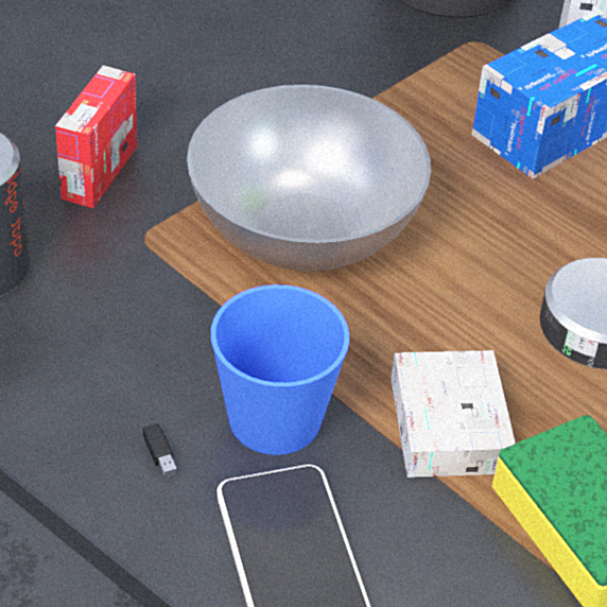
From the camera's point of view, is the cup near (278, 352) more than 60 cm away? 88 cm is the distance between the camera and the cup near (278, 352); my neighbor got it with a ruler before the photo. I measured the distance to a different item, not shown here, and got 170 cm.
Yes

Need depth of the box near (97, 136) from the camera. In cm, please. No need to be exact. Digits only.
98

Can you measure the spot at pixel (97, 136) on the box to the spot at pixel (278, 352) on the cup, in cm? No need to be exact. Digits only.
20

